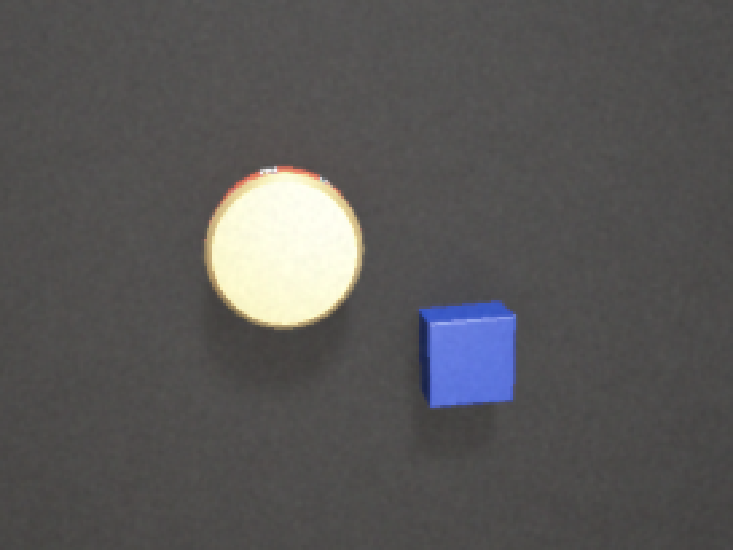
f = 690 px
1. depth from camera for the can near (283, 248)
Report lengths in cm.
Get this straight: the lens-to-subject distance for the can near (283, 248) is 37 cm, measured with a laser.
37 cm
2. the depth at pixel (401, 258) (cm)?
41.8 cm
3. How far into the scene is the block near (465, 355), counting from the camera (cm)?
40.8 cm
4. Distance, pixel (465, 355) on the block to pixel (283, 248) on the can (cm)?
12.3 cm
